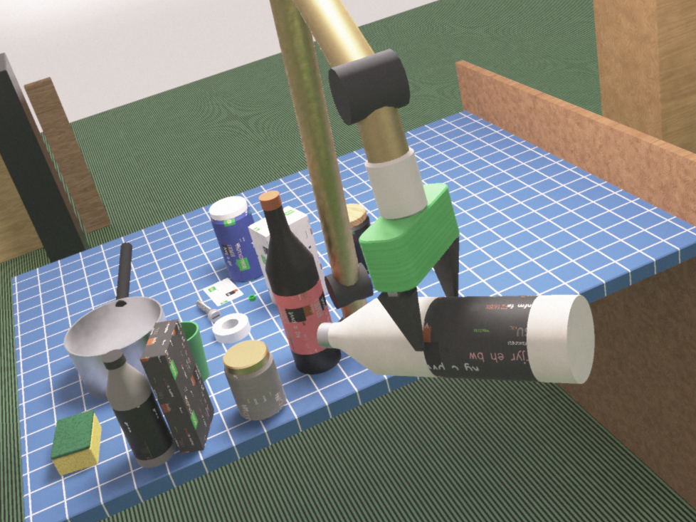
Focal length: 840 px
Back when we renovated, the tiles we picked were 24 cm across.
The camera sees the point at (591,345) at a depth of 86.3 cm.
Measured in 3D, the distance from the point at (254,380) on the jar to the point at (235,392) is 4.3 cm.
